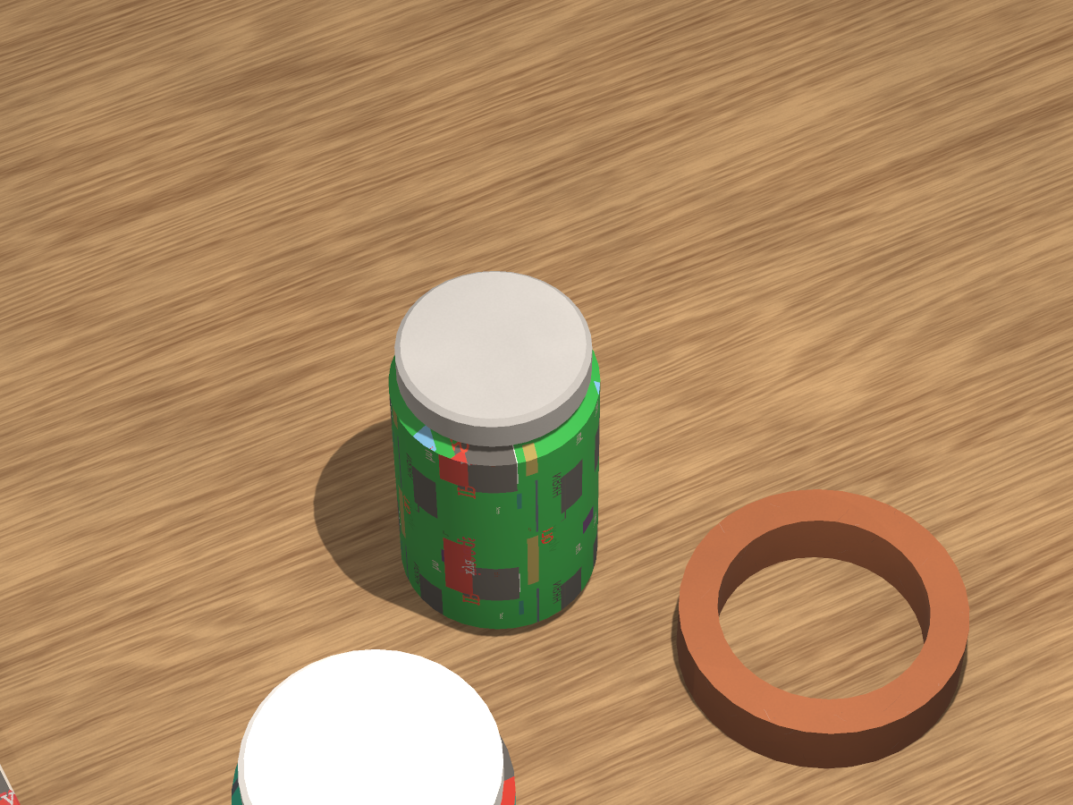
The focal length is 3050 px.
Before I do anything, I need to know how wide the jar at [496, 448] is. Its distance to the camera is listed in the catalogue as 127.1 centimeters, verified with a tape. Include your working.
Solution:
Distance from the camera = 127.1 cm (given)
Edge pixels: (393, 449), (598, 449)
Size in pixels = 598 − 393 = 205 px
Physical size = distance from the camera × size in pixels ÷ focal length = 127.1 × 205 ÷ 3050 = 8.5 cm
